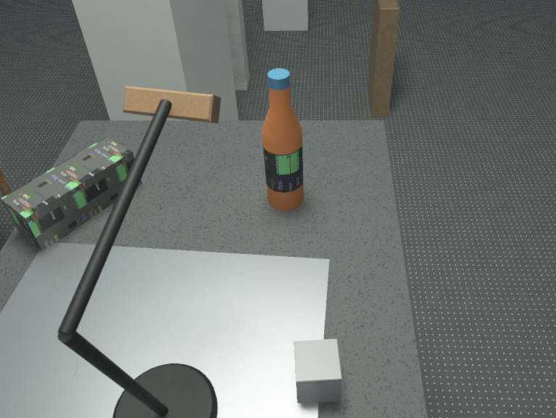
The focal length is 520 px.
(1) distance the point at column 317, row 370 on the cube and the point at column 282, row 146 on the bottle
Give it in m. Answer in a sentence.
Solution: Measured in 3D, the distance from the point at column 317, row 370 on the cube to the point at column 282, row 146 on the bottle is 0.32 metres.
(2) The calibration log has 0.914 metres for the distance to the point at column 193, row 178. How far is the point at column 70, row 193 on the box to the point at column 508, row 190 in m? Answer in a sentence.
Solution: Measured point to point, the point at column 70, row 193 on the box and the point at column 508, row 190 are 1.838 metres apart.
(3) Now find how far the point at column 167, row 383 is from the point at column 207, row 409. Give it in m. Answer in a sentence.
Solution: Measured in 3D, the distance from the point at column 207, row 409 to the point at column 167, row 383 is 0.059 metres.
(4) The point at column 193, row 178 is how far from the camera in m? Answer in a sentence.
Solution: In camera coordinates, the point at column 193, row 178 has a depth of 0.914 metres.
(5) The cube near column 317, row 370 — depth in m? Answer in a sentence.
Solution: The z-distance from the camera to the cube near column 317, row 370 is 0.584 metres.
